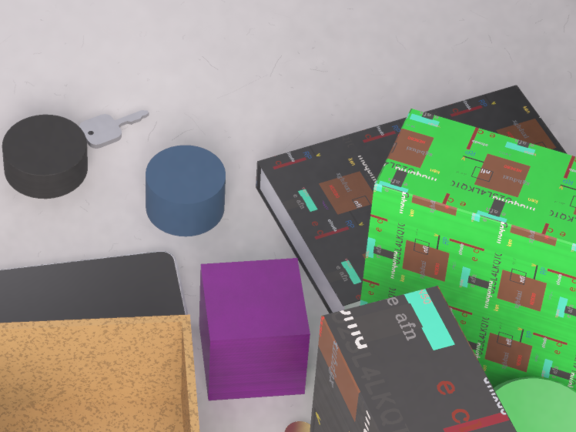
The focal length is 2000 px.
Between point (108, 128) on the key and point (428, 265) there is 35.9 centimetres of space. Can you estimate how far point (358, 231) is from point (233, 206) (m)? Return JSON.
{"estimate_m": 0.091}
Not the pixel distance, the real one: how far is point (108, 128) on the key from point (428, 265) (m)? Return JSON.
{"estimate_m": 0.359}
